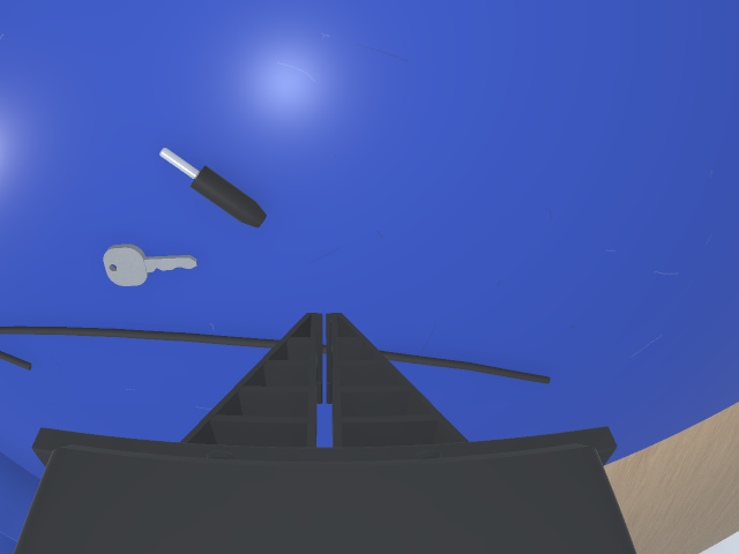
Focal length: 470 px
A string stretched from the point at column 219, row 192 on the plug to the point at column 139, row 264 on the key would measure 5.8 cm.
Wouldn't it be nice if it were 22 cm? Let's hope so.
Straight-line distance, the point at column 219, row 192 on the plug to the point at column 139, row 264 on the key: 5.8 cm.
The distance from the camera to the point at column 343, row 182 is 19 cm.
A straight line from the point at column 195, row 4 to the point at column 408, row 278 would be 15.1 cm long.
